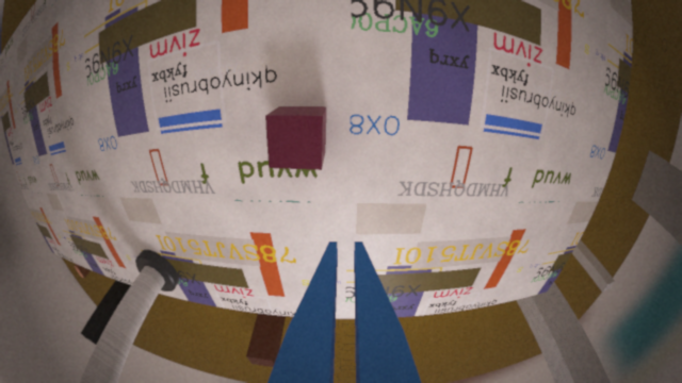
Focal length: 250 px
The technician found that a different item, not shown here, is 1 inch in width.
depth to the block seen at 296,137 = 7.4 inches
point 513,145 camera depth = 9.1 inches
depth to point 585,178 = 9.7 inches
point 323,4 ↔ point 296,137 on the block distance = 4.9 inches
